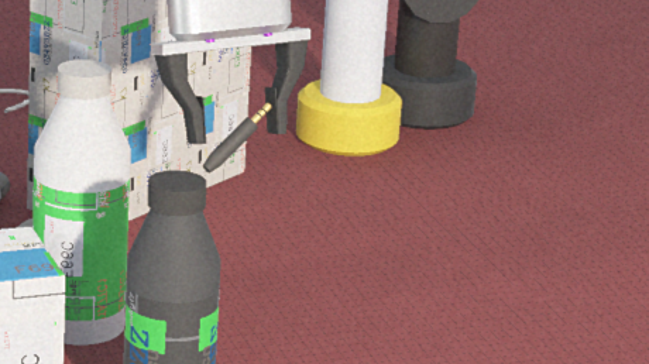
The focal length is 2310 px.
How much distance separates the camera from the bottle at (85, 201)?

1.28 metres

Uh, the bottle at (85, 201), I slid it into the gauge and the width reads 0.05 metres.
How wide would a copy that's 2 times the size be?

0.1 metres

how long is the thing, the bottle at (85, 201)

0.16 metres

